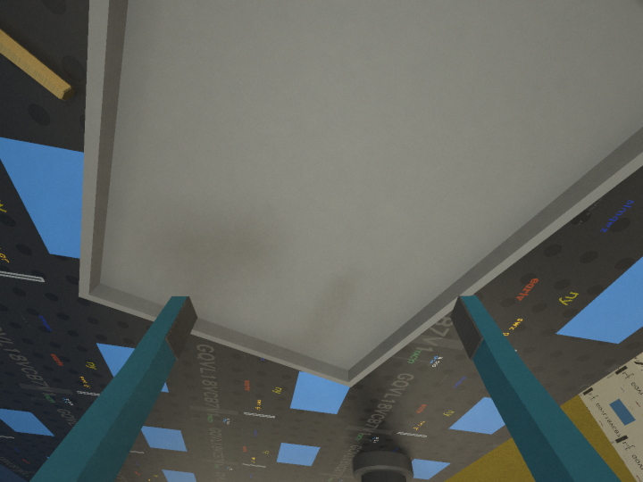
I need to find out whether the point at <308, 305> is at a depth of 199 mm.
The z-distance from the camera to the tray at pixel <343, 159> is 151 mm.
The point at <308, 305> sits 222 mm from the camera.
